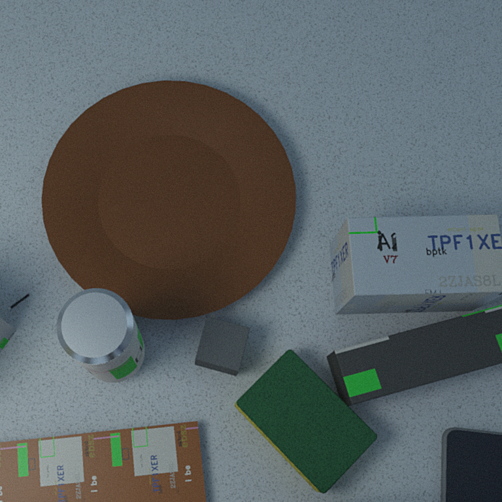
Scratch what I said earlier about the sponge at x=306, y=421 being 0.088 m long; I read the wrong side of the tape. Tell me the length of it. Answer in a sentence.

It measures roughly 0.098 m.

